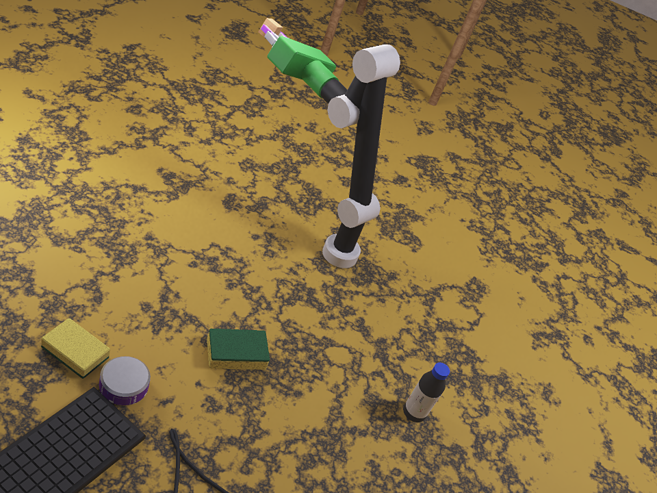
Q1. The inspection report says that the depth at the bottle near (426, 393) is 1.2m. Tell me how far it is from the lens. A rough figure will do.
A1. 1.2m.

